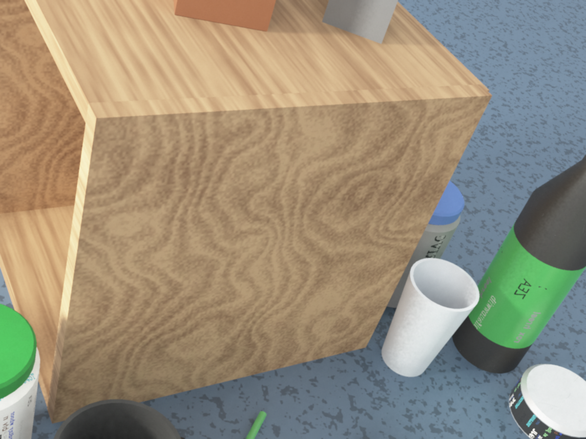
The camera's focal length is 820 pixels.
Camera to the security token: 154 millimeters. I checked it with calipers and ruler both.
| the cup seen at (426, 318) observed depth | 739 millimeters |
